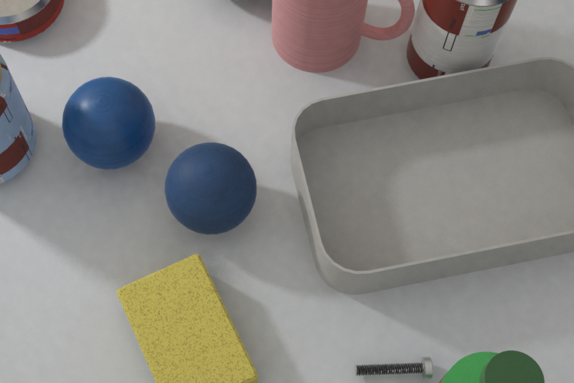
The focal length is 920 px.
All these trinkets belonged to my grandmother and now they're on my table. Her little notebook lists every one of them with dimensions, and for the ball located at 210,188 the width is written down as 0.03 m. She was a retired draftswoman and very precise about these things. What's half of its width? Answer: 0.015 m
